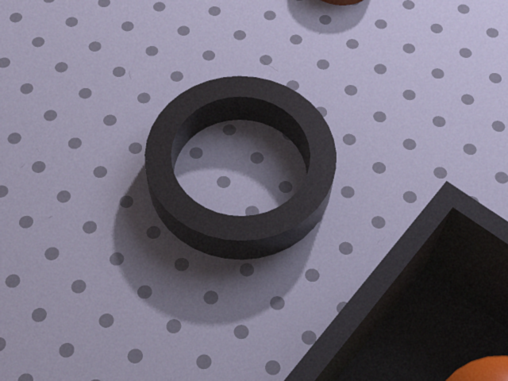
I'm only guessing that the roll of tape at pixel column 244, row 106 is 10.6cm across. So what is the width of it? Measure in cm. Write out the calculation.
Depth ≈ 48.2 cm
Endpoints: (145, 167), (336, 167)
Apparent size = 336 - 145 = 191 px
Focal length ≈ 890 px
Physical size = depth × apparent size / focal length = 48.2 × 191 / 890 = 10.3 cm
